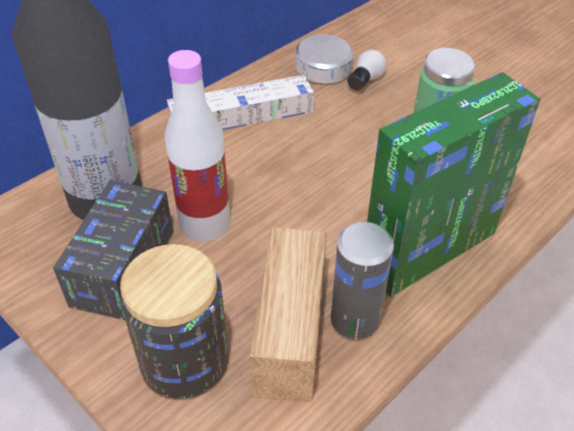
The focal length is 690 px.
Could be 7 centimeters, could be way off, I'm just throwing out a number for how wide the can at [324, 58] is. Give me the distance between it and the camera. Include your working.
True size ≈ 8.1 cm
Endpoints: (296, 57), (352, 60)
Size in the image = √((352 - 296)² + (60 - 57)²) = 56 px
Depth = focal length × true size / size in the image = 690 × 8.1 / 56 = 99.8 cm
